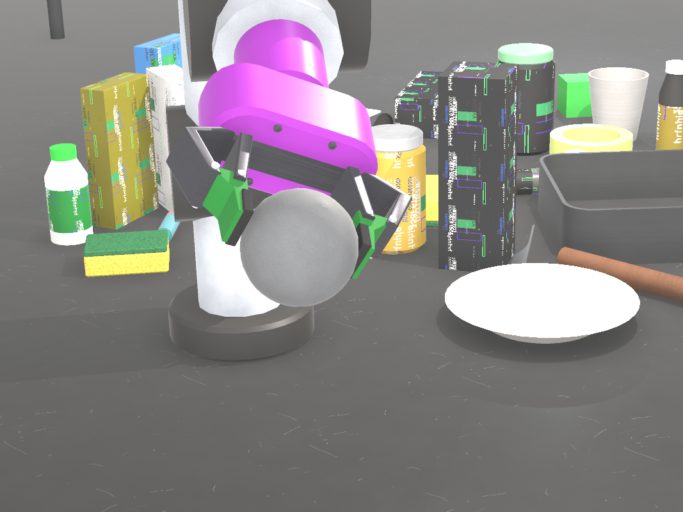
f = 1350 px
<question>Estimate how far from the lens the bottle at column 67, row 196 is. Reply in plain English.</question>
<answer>Around 155.3 centimeters.</answer>
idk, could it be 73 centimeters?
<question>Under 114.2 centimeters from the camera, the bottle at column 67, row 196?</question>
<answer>Nope.</answer>
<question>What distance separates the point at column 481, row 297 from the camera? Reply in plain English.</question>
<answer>I'd say 136.9 centimeters.</answer>
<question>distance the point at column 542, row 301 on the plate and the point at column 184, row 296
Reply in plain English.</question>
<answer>Around 36.1 centimeters.</answer>
